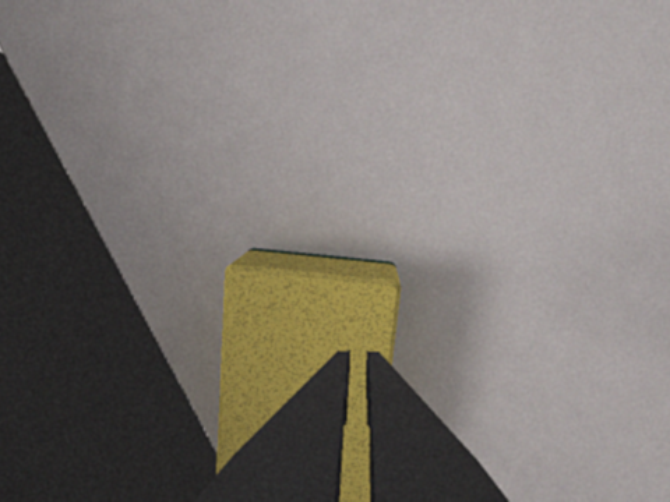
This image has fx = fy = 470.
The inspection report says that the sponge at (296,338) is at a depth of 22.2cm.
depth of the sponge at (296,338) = 22.2cm
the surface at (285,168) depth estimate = 25.1cm
